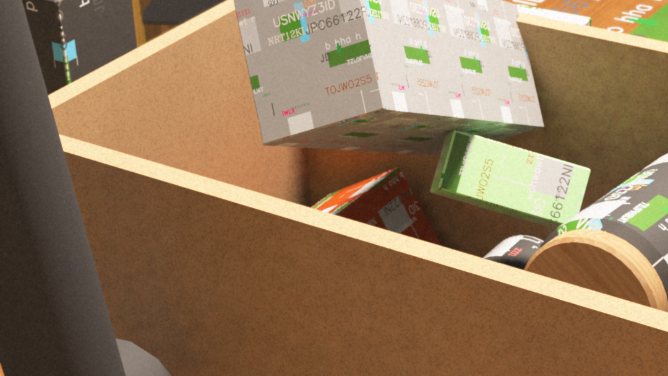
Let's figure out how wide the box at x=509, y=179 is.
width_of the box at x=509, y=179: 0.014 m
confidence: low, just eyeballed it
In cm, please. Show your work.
Depth ≈ 81.7 cm
Endpoints: (501, 213), (519, 148)
Size in pixels = sqrt((519 - 501)^2 + (213 - 148)^2) = 67 px
Focal length ≈ 1600 px
Physical size = depth * size in pixels / focal length = 81.7 * 67 / 1600 = 3.4 cm
